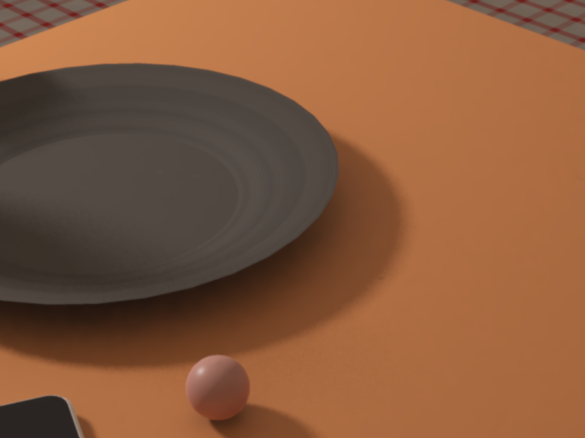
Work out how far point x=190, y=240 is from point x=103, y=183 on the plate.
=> ~2.9 inches.
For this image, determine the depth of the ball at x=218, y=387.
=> ~23.2 inches.
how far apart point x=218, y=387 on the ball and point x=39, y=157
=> ~9.6 inches.
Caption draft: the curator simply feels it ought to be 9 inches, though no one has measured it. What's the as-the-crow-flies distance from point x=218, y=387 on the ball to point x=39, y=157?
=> ~9.6 inches.
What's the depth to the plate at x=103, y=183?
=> ~29.9 inches.
